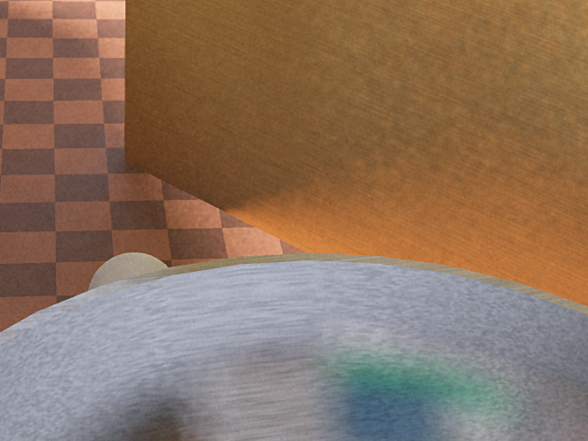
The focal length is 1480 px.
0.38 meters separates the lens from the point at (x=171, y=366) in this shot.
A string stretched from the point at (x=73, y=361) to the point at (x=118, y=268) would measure 0.095 meters.
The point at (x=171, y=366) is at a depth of 0.38 meters.
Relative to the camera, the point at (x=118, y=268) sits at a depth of 0.456 meters.
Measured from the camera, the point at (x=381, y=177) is 0.485 meters away.
